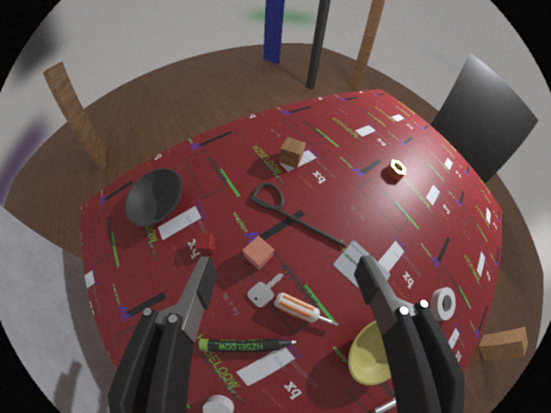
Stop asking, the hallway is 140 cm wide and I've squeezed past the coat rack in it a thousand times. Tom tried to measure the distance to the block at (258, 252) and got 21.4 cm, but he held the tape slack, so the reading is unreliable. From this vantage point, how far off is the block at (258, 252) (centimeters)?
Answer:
22 centimeters.
